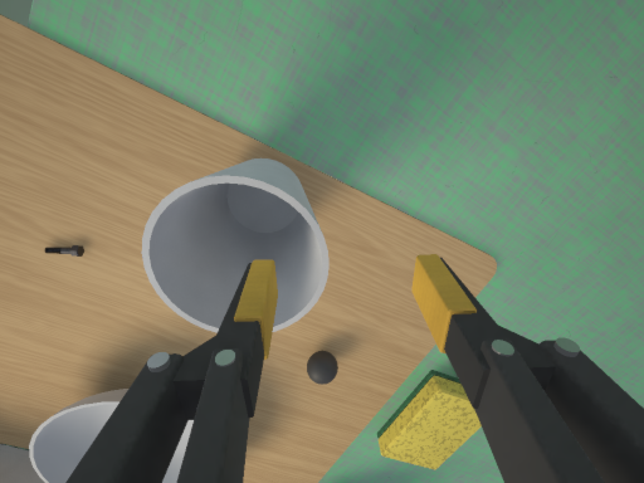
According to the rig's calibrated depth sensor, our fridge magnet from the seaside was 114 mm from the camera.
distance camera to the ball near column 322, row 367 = 265 mm
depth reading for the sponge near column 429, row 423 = 305 mm
